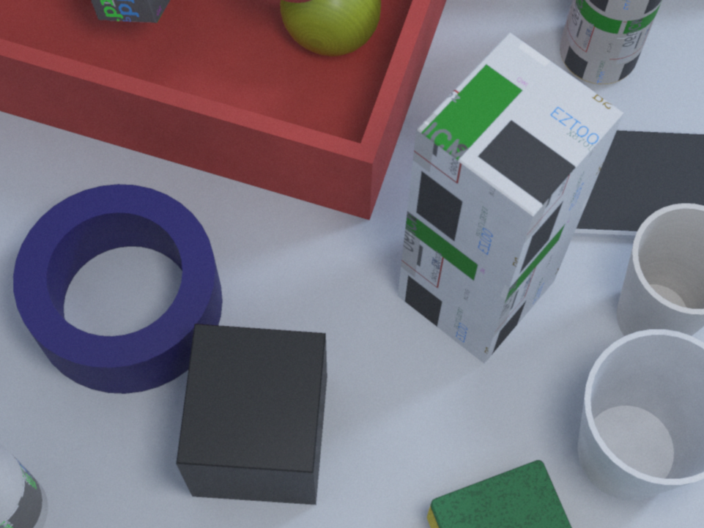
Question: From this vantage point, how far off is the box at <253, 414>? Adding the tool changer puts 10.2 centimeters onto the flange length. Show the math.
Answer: Actual size ≈ 7.3 cm
Endpoints: (183, 409), (323, 419)
Size in the image = √((323 - 183)² + (419 - 409)²) = 140 px
Focal length ≈ 1240 px
Depth = focal length × actual size / size in the image = 1240 × 7.3 / 140 = 64.7 cm
